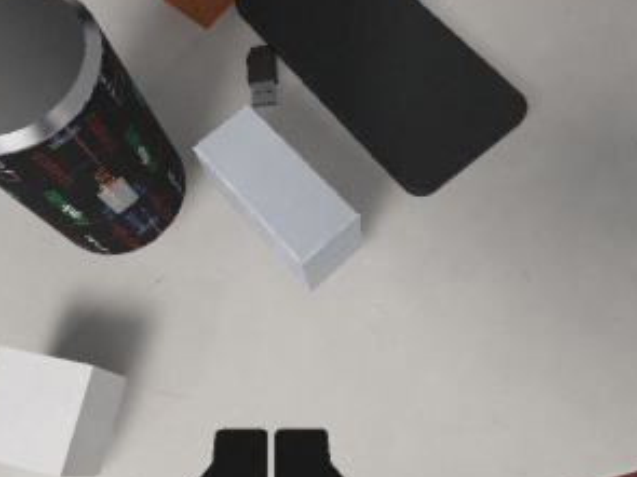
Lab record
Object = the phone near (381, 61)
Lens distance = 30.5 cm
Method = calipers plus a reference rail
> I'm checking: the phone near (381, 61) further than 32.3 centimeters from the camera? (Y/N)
N
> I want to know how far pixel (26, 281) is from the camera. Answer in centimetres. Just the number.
29.3
